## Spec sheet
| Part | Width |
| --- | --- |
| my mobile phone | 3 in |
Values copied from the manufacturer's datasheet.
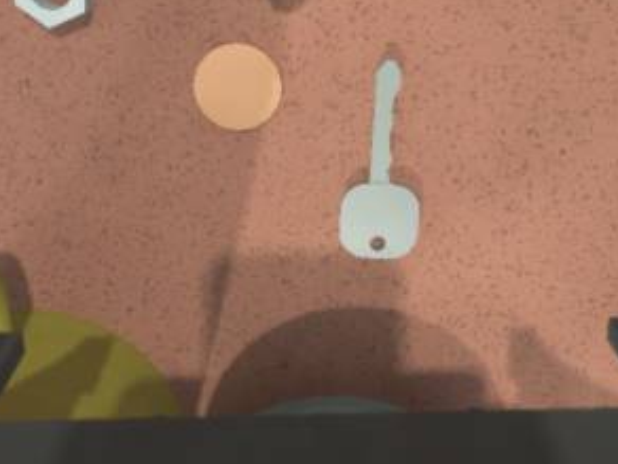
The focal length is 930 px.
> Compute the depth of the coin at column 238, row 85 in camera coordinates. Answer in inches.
8.8 in
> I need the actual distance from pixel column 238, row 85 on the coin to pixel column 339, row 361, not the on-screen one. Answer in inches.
3.1 in
